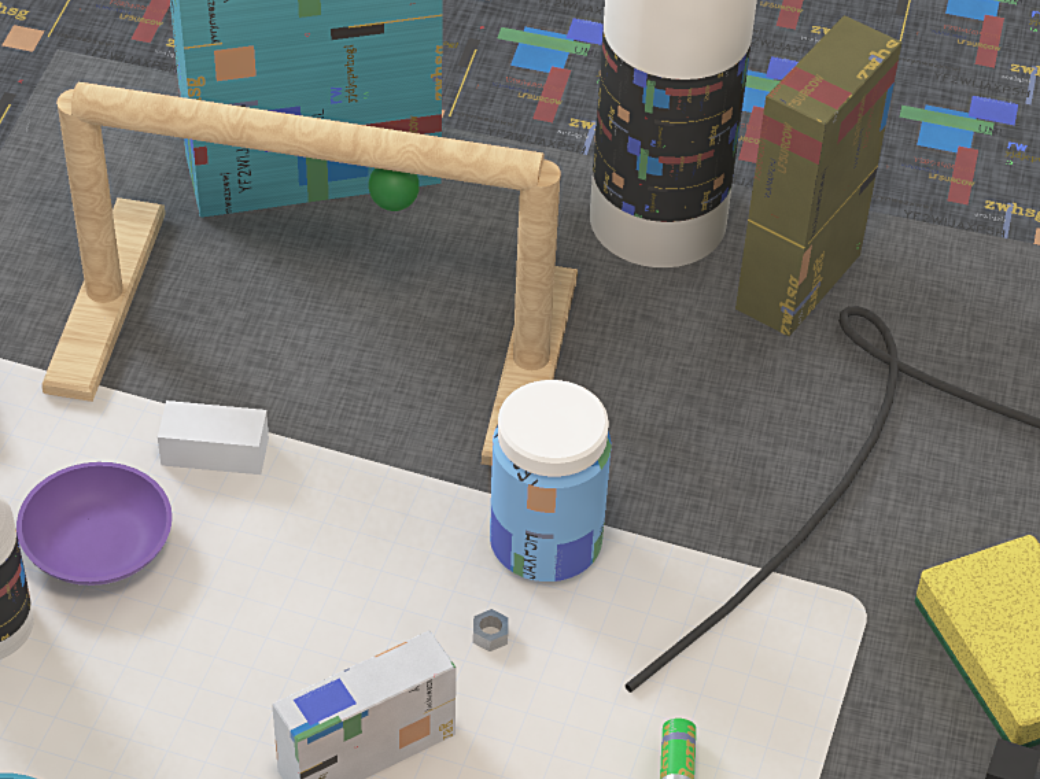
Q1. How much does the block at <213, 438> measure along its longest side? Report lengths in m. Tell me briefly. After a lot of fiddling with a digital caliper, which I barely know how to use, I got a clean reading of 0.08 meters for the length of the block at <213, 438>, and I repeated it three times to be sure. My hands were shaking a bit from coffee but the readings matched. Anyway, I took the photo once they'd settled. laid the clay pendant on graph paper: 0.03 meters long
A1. The stated value is 0.08 meters.

